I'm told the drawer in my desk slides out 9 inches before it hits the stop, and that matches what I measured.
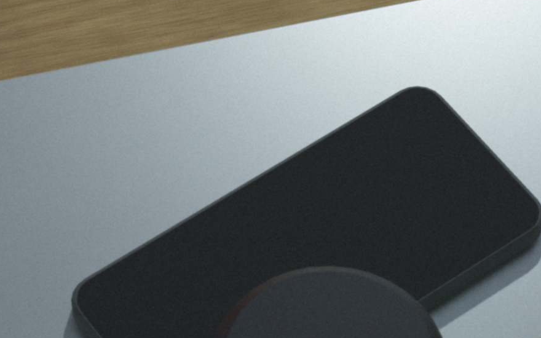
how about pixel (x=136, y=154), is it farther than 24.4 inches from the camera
yes
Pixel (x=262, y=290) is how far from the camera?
26.6 inches
